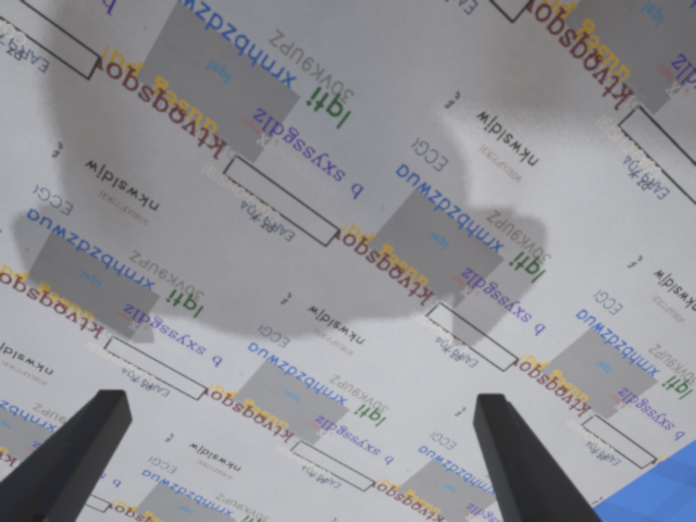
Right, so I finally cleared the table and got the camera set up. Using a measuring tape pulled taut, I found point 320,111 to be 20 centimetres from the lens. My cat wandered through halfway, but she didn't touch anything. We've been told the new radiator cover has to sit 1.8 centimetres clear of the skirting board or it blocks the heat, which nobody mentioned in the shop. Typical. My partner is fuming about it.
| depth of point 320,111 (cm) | 20 |
